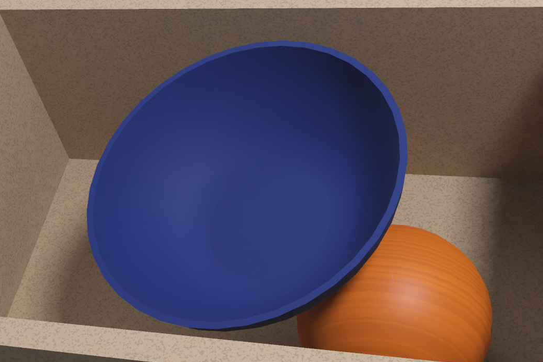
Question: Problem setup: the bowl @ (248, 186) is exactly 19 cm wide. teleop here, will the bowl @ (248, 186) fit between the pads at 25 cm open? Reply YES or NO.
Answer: YES

